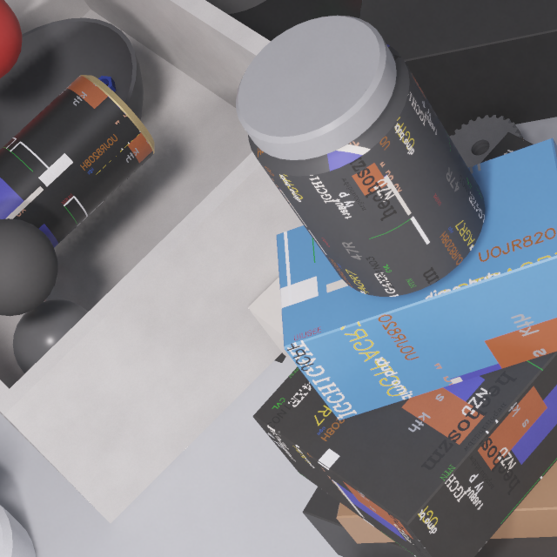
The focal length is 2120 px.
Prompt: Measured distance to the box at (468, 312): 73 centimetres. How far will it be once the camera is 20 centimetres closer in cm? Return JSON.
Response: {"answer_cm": 53}

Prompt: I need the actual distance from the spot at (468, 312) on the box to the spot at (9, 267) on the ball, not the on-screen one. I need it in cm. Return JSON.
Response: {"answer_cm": 27.4}

